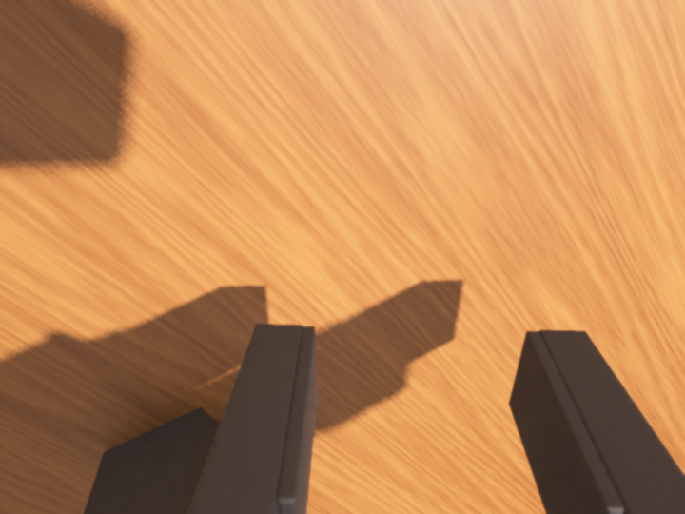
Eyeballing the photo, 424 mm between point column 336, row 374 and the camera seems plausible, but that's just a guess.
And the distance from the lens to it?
143 mm.
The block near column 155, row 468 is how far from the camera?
131 mm.
